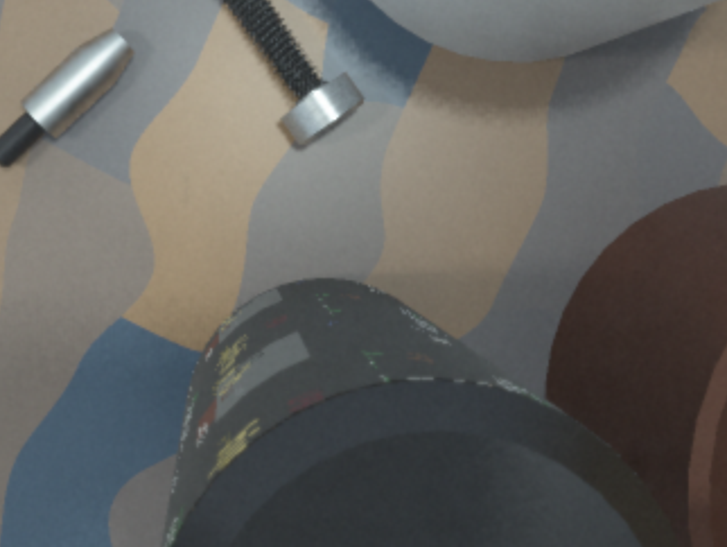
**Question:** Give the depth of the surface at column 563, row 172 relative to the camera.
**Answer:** 9.9 inches

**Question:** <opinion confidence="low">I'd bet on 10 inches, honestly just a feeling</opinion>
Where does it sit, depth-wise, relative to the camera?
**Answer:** 9.9 inches

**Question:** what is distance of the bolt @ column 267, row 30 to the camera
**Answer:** 9.2 inches

